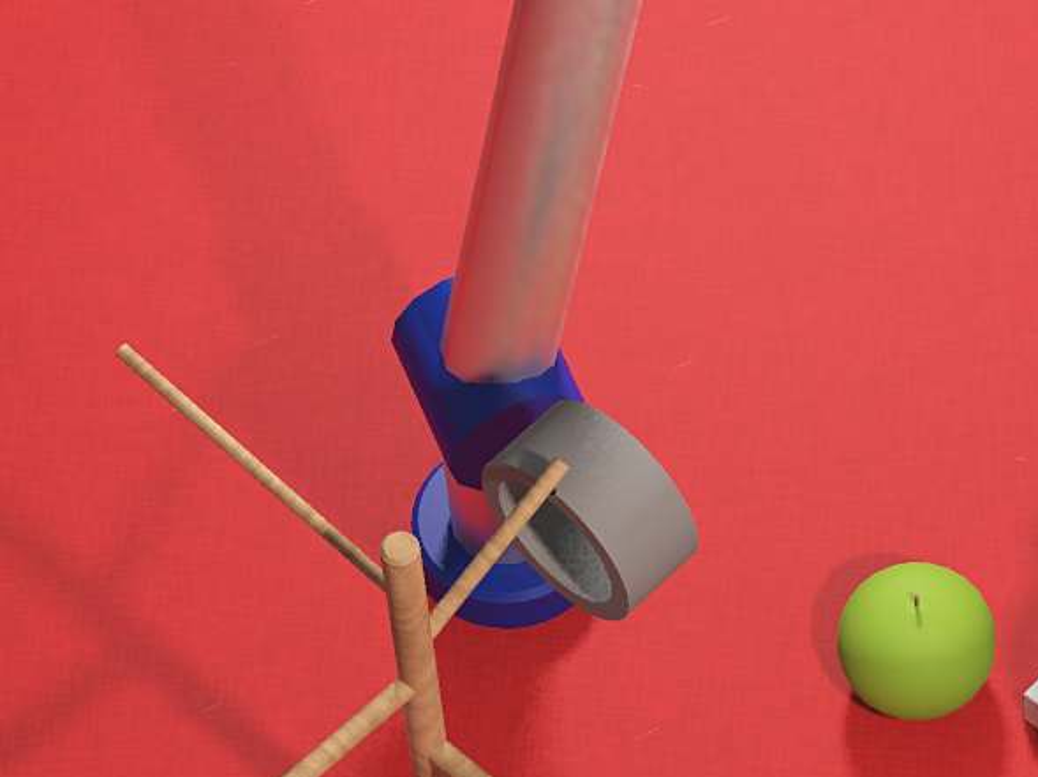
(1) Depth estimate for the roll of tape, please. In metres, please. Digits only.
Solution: 2.83
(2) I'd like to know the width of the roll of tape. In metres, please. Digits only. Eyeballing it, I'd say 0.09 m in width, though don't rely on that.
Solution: 0.1
